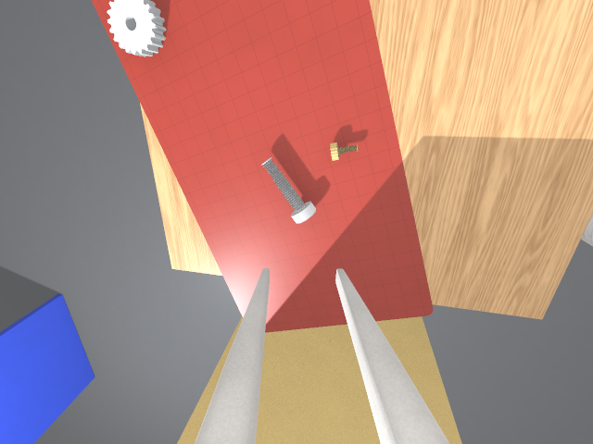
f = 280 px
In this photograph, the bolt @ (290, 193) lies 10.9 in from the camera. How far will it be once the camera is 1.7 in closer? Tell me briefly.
Going by the figure you gave, it's 9.2 in.
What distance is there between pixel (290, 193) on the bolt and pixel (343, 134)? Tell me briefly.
I get 2.9 in.
